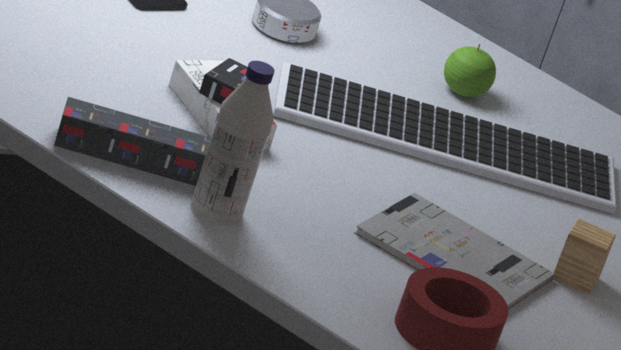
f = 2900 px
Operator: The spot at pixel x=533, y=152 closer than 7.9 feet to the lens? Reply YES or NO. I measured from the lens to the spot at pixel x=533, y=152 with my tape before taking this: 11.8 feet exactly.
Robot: NO
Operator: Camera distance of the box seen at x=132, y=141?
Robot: 10.8 feet
